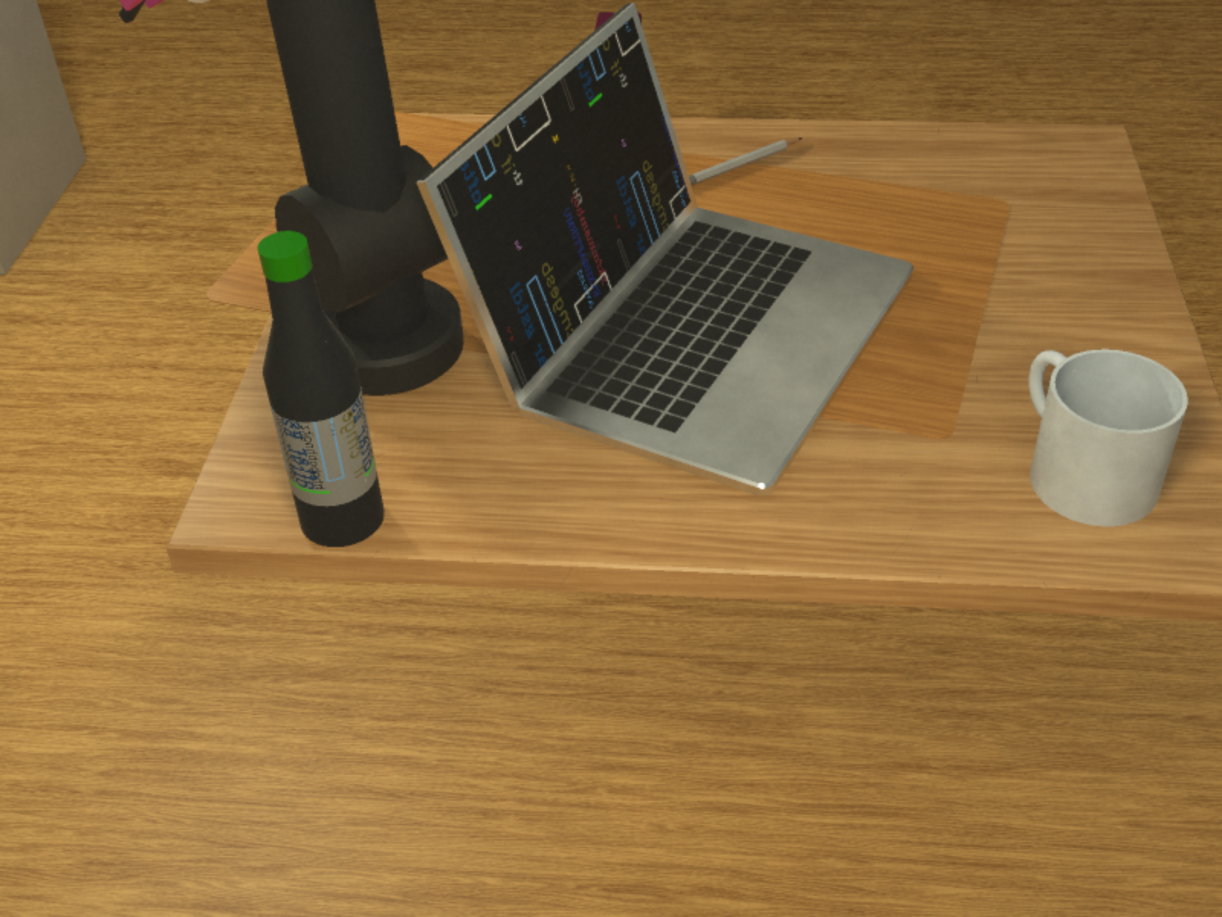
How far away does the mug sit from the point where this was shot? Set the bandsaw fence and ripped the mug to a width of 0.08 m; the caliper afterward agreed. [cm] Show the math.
True span = 8.0 cm (your figure)
Edges: (1037, 437), (1176, 437)
Apparent span = 1176 − 1037 = 139 px
Focal length ≈ 1430 px
Depth = focal length × true span ÷ apparent span = 1430 × 8.0 ÷ 139 = 82.3 cm
